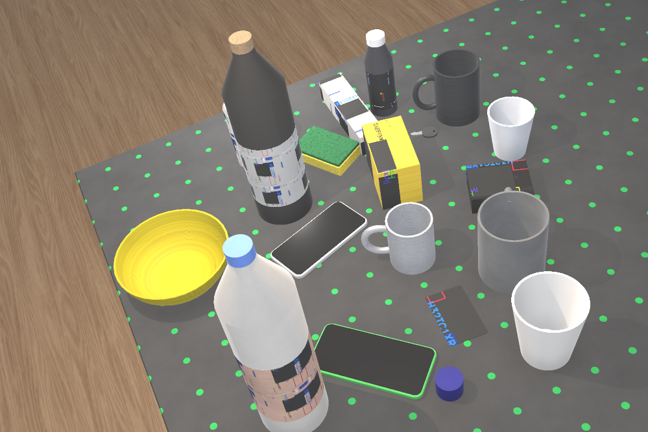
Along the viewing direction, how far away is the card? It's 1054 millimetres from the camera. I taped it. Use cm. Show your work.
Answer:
Distance = 105.4 cm (from the question)
Answer: 105.4 cm
